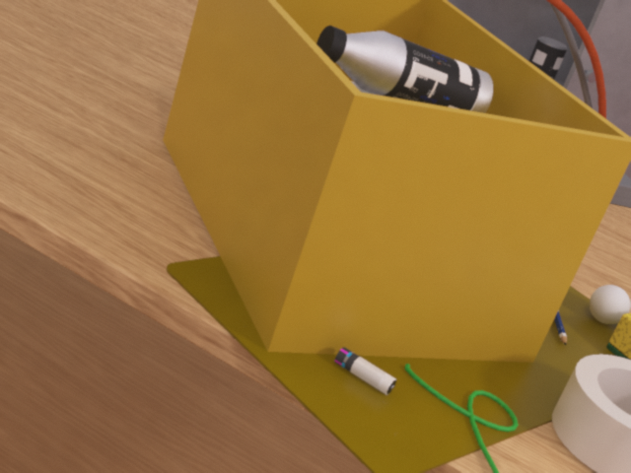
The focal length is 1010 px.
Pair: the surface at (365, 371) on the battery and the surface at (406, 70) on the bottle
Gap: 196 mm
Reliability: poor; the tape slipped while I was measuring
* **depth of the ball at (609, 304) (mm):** 999
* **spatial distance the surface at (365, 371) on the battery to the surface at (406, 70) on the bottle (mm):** 270
